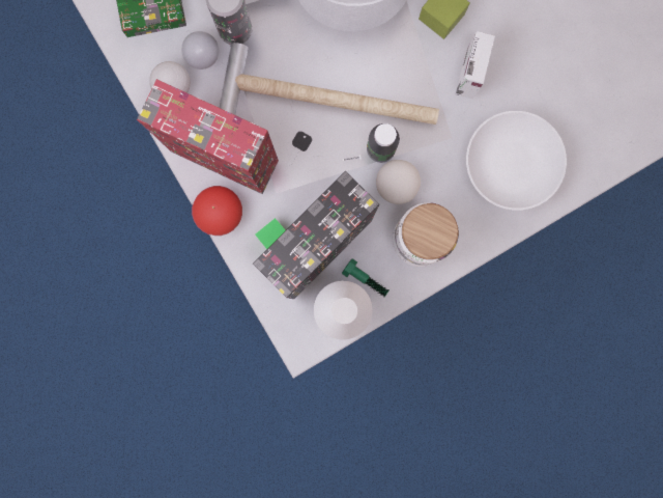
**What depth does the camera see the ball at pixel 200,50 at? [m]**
Approx. 1.192 meters

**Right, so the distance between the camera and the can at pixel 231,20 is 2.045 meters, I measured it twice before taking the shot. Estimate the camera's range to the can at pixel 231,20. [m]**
2.045 meters

